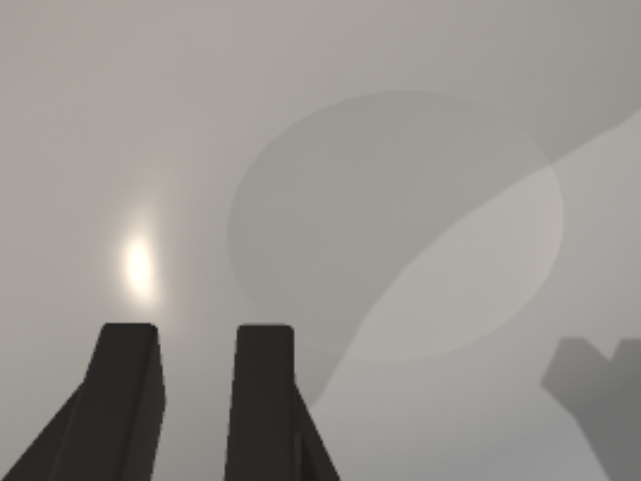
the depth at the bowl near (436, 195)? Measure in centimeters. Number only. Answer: 14.7
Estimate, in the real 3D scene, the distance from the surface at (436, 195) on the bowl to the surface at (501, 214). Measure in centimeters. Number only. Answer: 1.5
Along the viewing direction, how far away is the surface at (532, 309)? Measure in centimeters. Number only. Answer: 16.6
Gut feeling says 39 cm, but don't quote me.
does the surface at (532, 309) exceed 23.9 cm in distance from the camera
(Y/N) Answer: N
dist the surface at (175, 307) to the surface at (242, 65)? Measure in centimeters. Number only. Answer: 6.3
